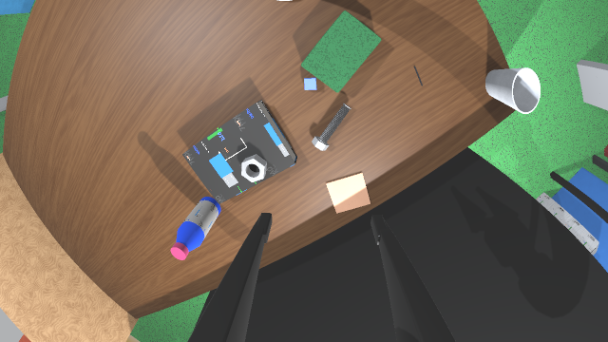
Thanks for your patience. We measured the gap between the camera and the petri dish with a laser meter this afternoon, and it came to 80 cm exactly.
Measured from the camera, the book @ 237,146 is 40.4 cm away.
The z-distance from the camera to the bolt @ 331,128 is 39.7 cm.
